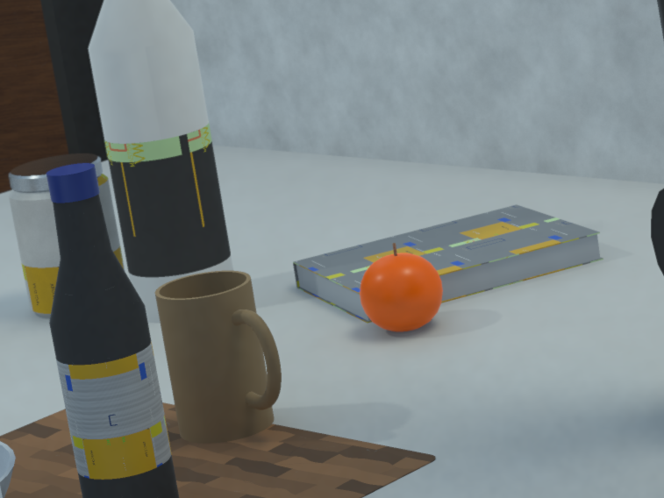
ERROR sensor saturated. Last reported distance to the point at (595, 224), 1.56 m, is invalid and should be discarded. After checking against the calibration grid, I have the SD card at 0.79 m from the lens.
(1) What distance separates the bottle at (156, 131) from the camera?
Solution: 1.81 m
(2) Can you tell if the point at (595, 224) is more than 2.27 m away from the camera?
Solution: No
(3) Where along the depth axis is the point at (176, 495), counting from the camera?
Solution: 1.4 m
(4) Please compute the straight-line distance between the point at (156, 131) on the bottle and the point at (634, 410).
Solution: 0.52 m
